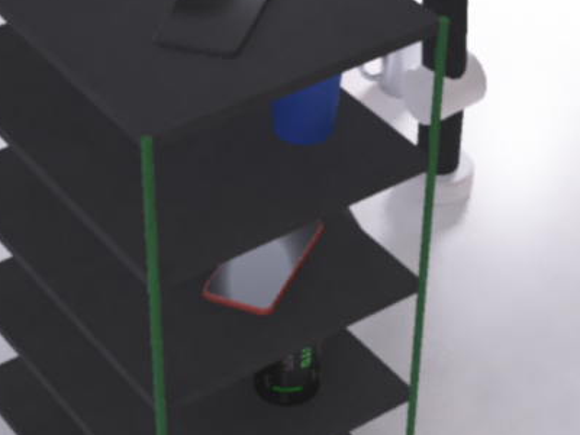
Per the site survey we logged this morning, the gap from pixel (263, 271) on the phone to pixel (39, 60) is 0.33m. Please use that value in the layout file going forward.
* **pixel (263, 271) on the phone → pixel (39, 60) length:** 0.33m
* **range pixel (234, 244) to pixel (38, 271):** 0.3m
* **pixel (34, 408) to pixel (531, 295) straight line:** 0.68m
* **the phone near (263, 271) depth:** 1.83m
